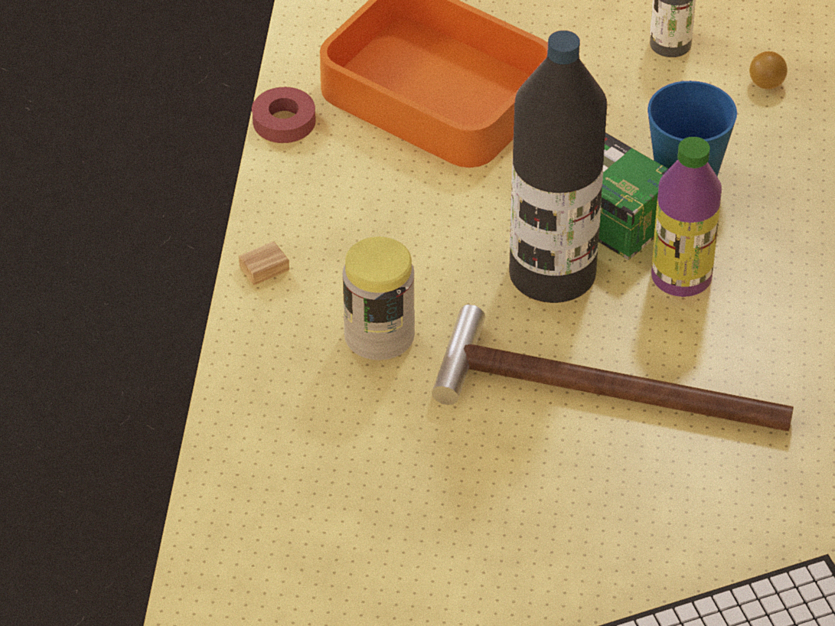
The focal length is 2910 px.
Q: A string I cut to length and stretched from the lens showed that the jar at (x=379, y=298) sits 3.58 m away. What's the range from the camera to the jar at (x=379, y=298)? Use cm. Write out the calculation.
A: Depth = 358.0 cm (as stated)
No estimate is needed, so the answer is 358.0 cm.
